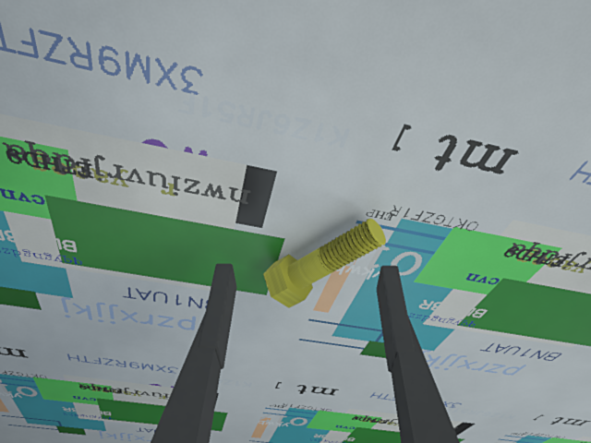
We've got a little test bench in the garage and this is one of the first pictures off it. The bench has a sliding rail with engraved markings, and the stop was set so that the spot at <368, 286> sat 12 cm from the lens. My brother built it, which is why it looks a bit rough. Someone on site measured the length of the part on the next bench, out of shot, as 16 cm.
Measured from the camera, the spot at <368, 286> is 12 cm away.
